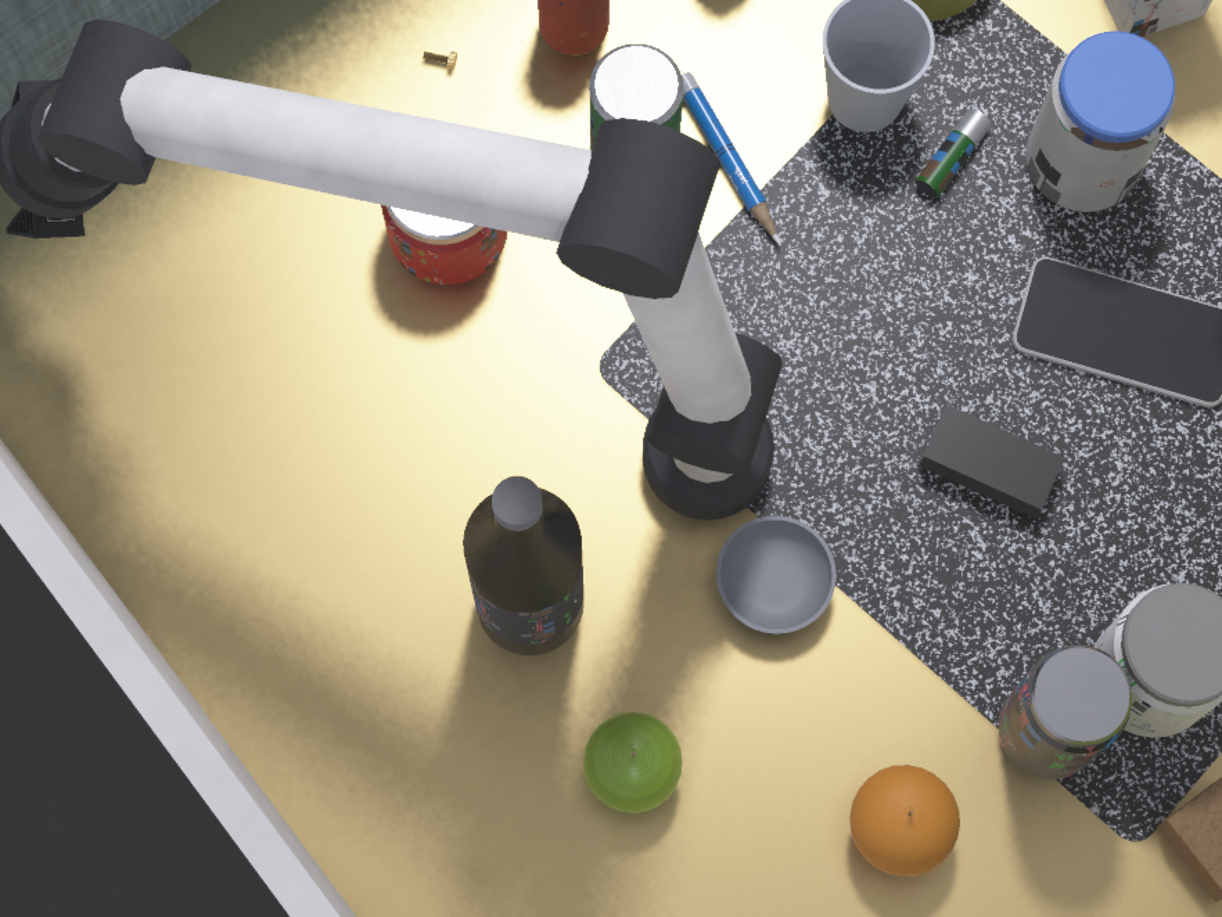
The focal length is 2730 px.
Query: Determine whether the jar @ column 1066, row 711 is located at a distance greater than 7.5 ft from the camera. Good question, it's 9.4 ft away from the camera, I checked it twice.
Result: Yes.
